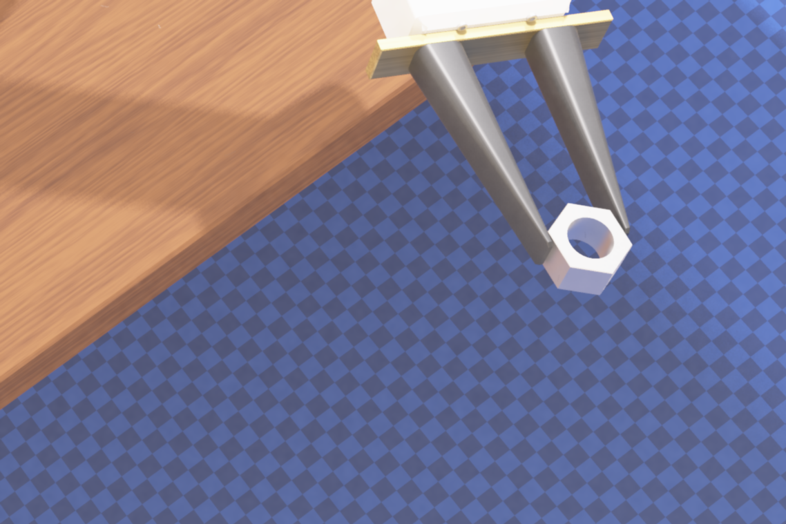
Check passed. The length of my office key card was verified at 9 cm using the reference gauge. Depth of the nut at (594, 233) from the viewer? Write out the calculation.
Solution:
Actual size: about 3.1 cm
Edges: (552, 244), (625, 256)
Size in pixels = sqrt((625 - 552)^2 + (256 - 244)^2) = 74 px
Focal length: about 2300 px
Distance from the camera = focal length * actual size / size in pixels = 2300 * 3.1 / 74 = 96.4 cm
